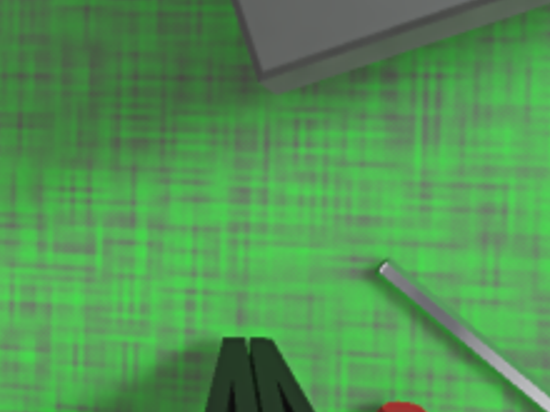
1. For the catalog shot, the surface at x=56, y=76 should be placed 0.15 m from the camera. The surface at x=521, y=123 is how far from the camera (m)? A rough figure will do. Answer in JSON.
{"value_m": 0.12}
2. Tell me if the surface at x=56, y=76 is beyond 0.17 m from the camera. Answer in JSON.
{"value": false}
